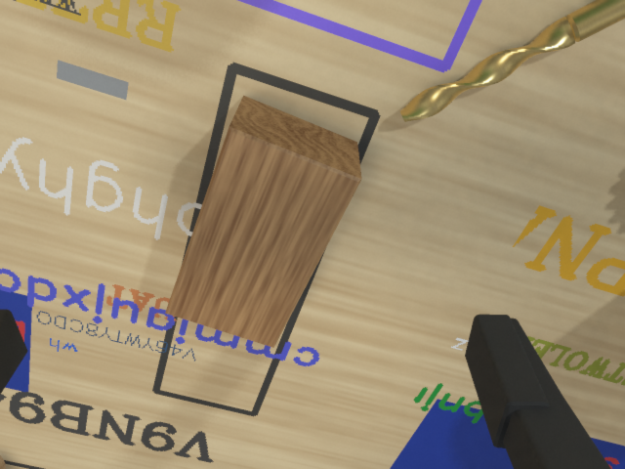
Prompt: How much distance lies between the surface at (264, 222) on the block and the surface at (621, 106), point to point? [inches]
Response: I'd say 4.8 inches.

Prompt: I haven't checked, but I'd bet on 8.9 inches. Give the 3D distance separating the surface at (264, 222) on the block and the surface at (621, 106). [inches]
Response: The distance is about 4.8 inches.

